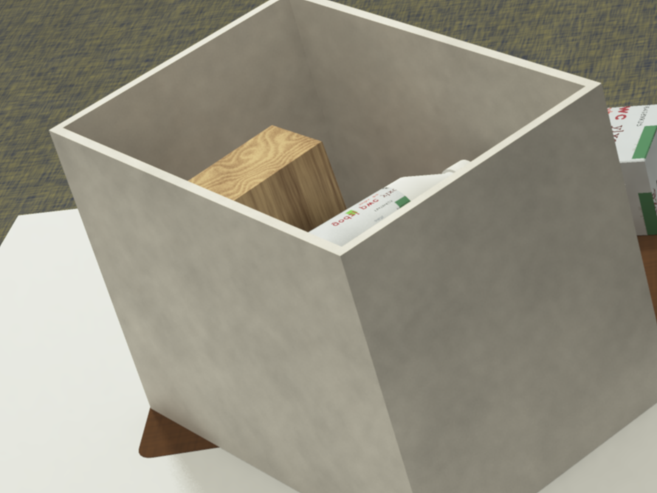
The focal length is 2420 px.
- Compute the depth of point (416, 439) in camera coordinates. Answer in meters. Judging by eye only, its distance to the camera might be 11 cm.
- 1.37 metres
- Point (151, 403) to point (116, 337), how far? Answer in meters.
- 0.11 metres
